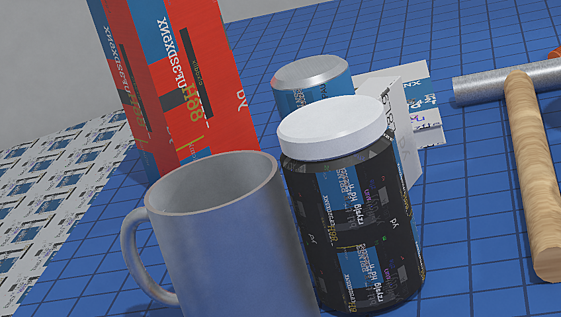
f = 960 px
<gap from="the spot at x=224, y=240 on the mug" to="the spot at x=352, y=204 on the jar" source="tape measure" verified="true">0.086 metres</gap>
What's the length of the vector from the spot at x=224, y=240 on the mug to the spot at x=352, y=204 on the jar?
0.086 metres
